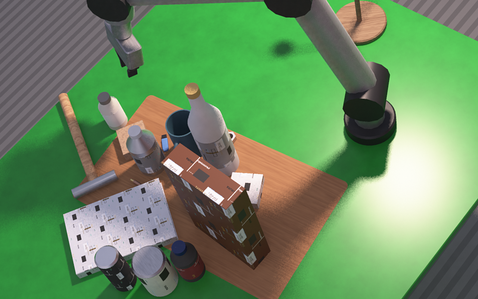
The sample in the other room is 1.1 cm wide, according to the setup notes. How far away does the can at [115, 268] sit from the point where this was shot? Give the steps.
Real size ≈ 5.1 cm
Edges: (106, 276), (125, 260)
Apparent size = √((125 − 106)² + (276 − 260)²) = 25 px
Focal length ≈ 830 px
Distance = focal length × real size ÷ apparent size = 830 × 5.1 ÷ 25 = 169.3 cm
